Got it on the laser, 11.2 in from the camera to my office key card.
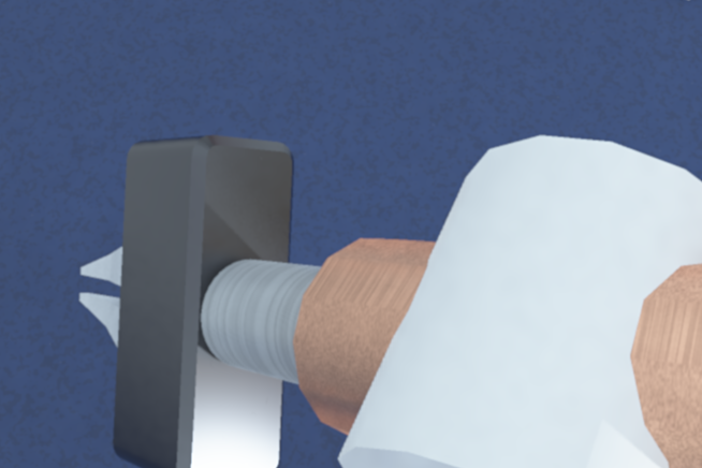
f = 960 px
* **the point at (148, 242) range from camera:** 14.5 in.
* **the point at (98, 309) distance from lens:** 17.3 in.
